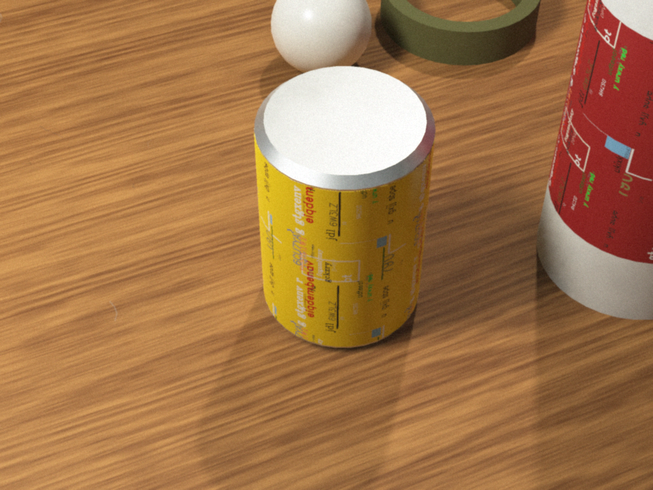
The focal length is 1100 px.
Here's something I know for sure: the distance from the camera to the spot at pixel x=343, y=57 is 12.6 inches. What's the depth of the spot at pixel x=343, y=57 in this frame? 12.6 inches
